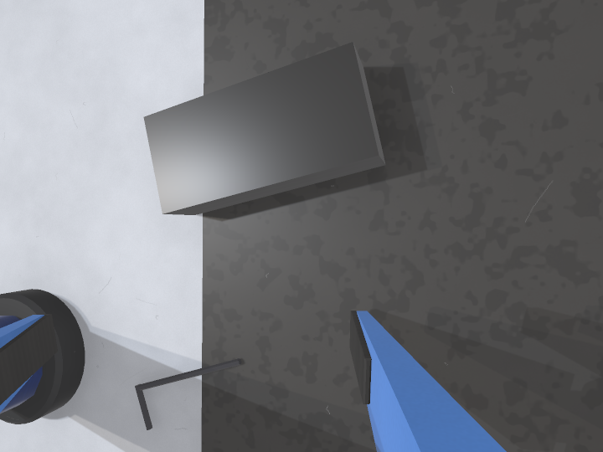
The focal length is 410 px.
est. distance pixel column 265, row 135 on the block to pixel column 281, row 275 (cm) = 8.2
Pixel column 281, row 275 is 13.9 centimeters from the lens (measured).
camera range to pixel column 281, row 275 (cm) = 13.9
